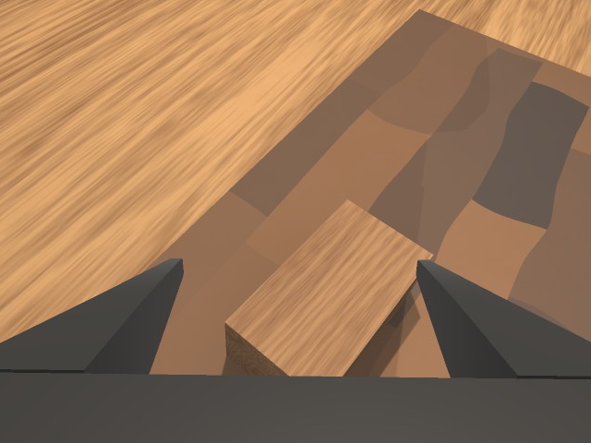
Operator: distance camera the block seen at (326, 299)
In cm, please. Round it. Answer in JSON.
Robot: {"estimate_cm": 20}
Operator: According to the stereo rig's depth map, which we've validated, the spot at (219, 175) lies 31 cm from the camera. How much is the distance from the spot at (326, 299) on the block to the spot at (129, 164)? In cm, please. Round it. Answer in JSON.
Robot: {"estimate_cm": 17}
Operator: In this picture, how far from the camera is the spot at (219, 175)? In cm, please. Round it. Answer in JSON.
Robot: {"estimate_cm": 31}
